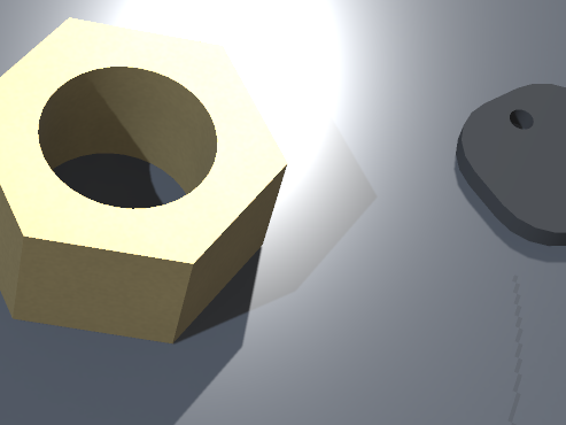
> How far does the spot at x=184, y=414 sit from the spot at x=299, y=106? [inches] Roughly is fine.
approximately 2 inches
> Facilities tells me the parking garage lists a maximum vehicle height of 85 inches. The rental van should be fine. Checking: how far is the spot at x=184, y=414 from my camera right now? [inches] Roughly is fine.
approximately 10 inches
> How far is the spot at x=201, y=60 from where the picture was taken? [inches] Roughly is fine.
approximately 11 inches
